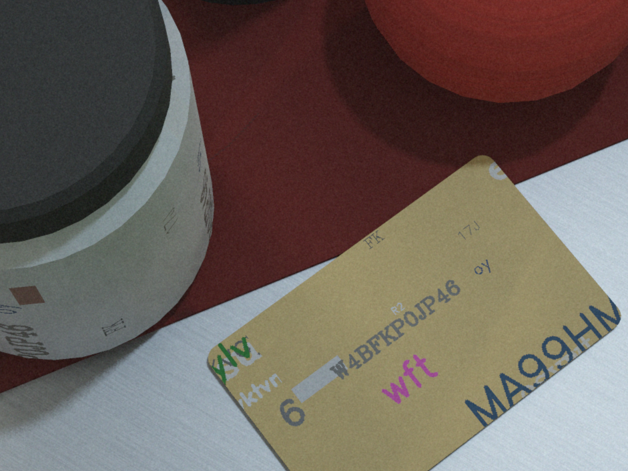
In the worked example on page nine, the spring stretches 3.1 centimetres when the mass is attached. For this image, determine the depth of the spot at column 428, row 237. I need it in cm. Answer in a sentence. Seen from the camera, the spot at column 428, row 237 lies at a depth of 40.6 centimetres.
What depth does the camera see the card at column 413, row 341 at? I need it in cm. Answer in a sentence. The depth at the card at column 413, row 341 is 39.8 centimetres.
